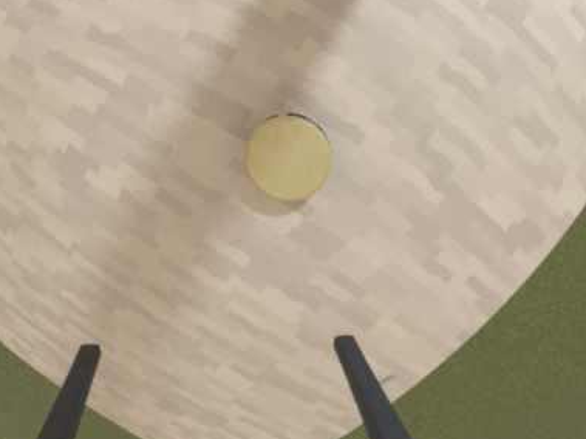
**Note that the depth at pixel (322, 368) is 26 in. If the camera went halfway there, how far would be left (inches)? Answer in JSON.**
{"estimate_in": 13}

